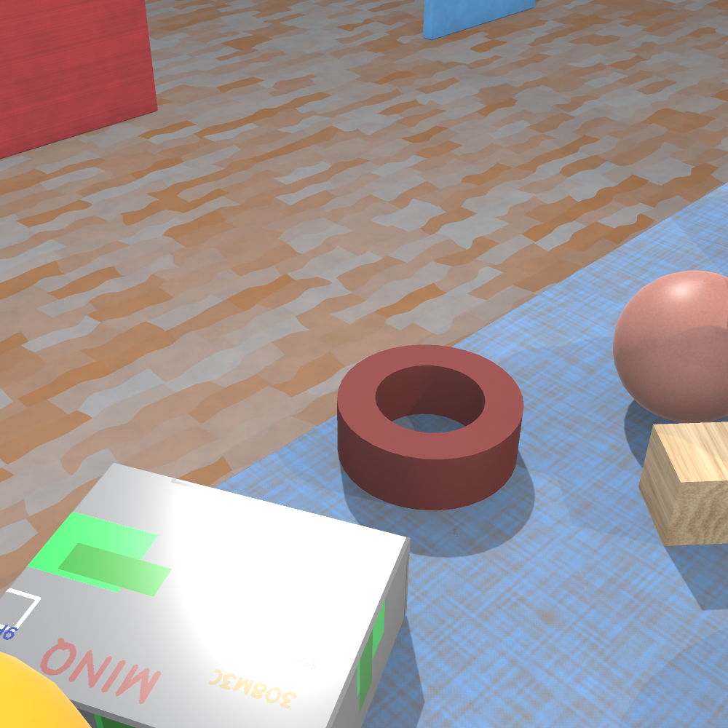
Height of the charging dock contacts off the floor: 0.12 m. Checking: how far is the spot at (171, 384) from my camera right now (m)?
about 1.661 m
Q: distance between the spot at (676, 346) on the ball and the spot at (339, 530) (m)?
about 0.115 m
